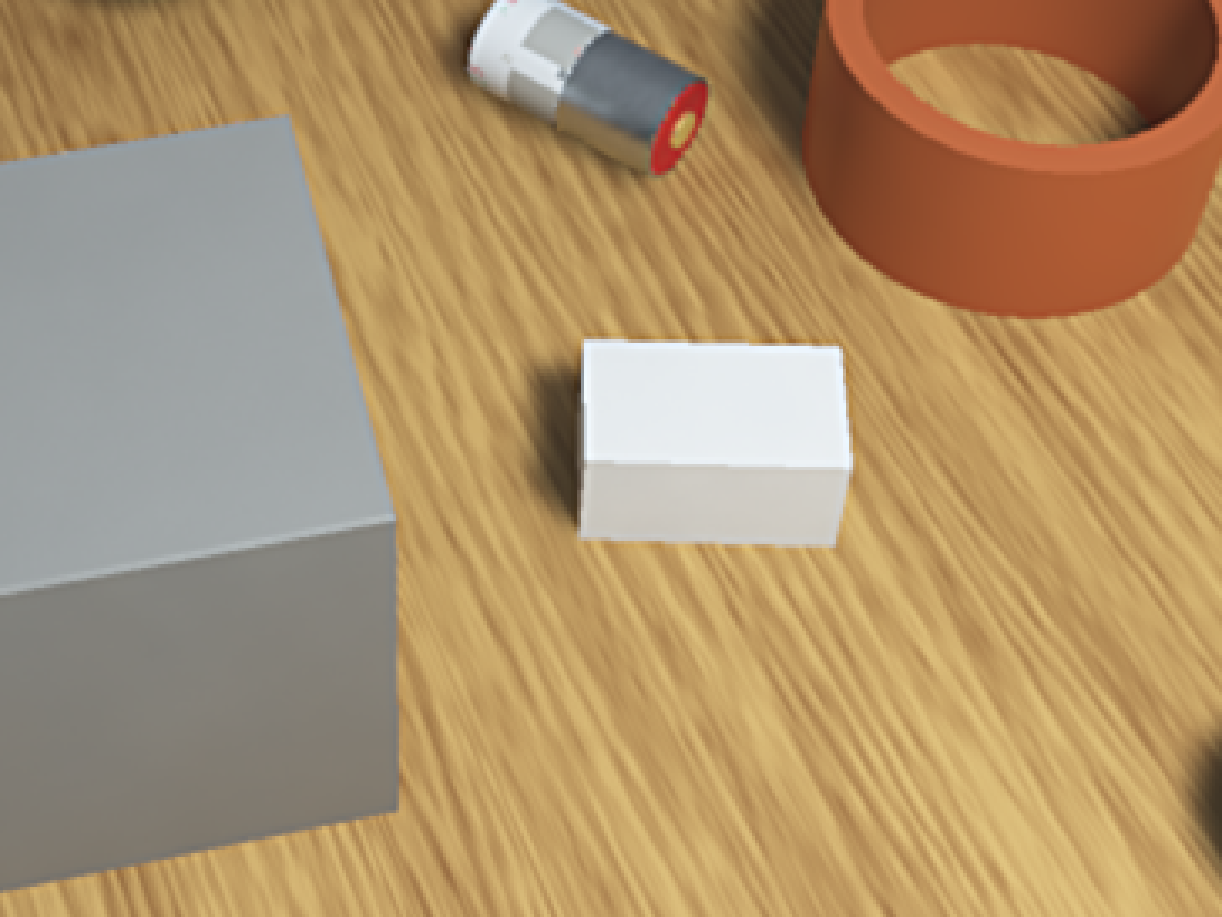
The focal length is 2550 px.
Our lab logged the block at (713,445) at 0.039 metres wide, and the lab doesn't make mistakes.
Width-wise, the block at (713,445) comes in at 0.039 metres.
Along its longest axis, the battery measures 0.041 metres.
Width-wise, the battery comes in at 0.019 metres.
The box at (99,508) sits 0.302 metres from the camera.
